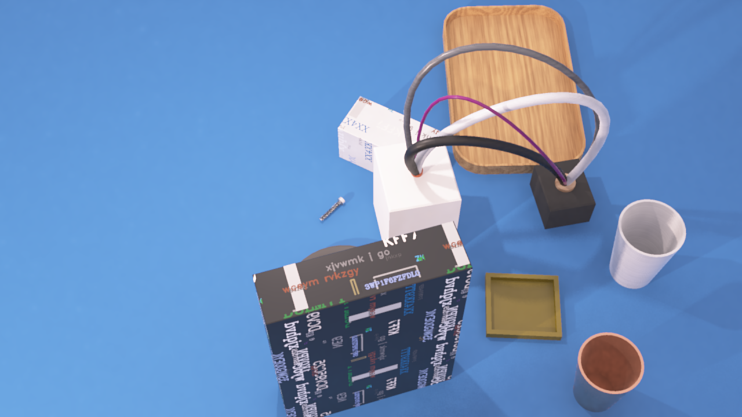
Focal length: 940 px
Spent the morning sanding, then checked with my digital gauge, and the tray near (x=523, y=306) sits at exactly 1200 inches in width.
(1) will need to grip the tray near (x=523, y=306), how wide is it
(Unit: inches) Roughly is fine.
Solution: It looks closer to 4 inches, so I'd double-check that 1200 inches.
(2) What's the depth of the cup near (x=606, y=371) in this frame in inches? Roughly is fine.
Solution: 46 inches
